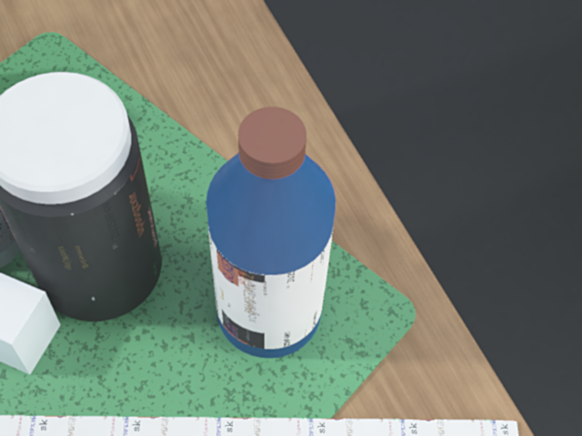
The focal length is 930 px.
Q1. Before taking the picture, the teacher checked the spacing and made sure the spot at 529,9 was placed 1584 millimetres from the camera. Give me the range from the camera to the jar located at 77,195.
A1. 459 millimetres.

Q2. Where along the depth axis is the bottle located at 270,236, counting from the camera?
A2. 452 millimetres.

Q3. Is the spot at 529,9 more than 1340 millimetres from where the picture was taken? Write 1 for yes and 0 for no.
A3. 1

